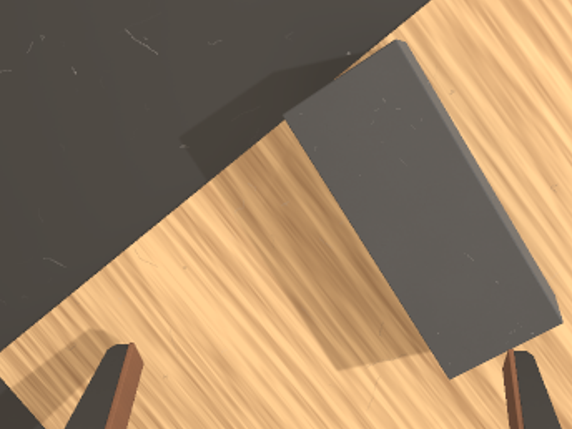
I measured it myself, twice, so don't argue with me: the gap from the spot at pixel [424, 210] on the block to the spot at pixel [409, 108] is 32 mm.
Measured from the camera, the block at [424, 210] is 211 mm away.
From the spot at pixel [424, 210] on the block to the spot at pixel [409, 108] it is 32 mm.
